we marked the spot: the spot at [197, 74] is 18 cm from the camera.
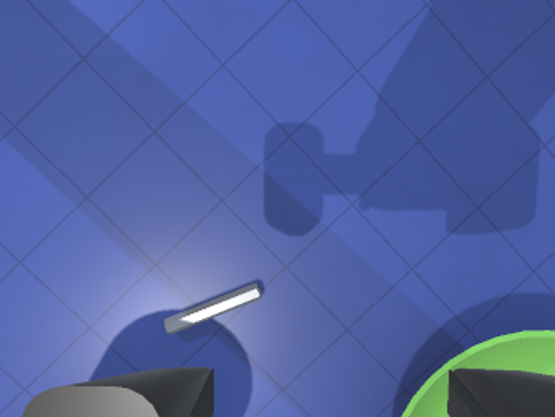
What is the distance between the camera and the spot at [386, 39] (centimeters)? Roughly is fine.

18 cm

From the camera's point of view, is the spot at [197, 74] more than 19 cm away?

nope

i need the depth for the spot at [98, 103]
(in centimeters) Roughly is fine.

18 cm

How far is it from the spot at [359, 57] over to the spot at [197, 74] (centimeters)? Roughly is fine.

6 cm

